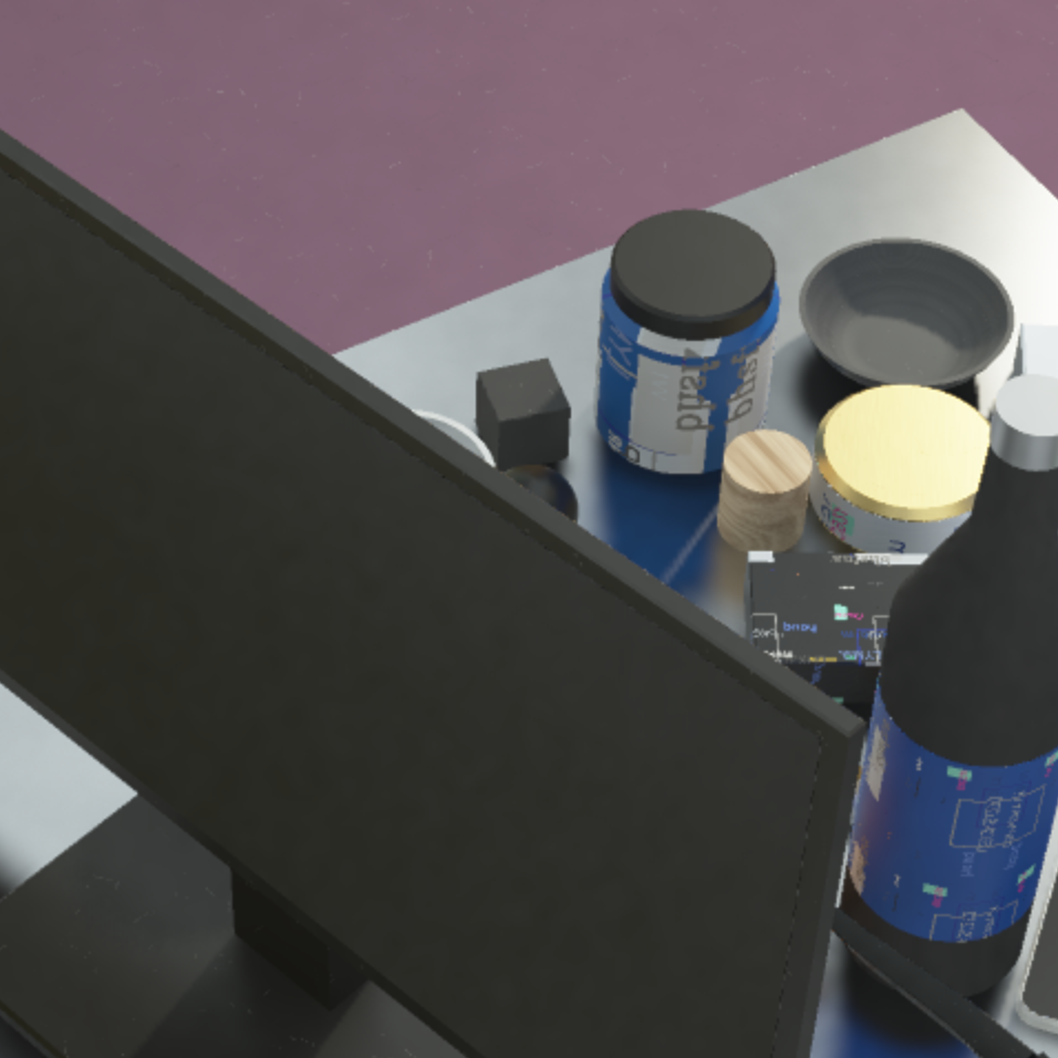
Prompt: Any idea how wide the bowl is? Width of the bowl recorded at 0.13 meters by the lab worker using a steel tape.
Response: 0.13 meters

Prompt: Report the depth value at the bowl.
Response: 2.06 meters

